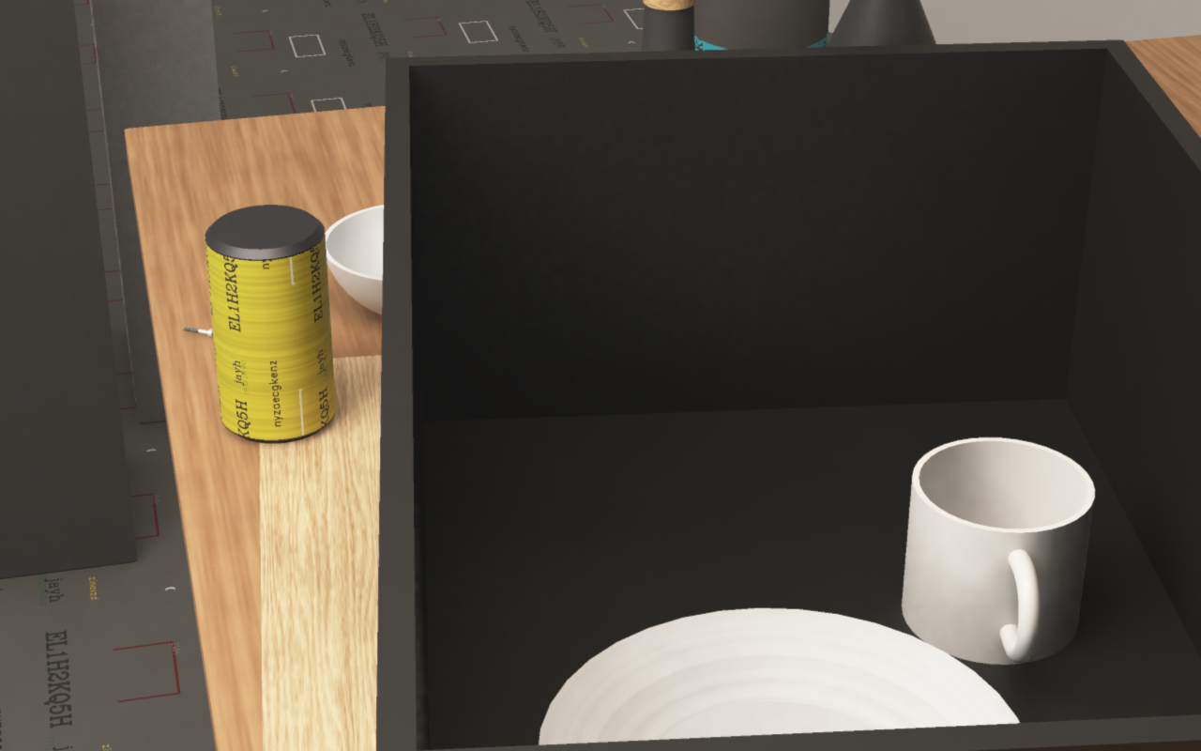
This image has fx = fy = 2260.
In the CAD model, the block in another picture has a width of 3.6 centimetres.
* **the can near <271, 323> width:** 6.4 centimetres
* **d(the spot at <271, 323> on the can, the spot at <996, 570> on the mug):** 42.3 centimetres
